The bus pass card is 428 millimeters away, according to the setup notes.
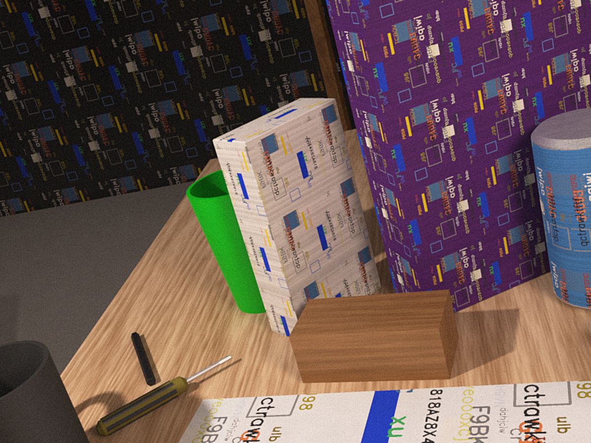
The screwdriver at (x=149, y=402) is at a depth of 532 millimeters.
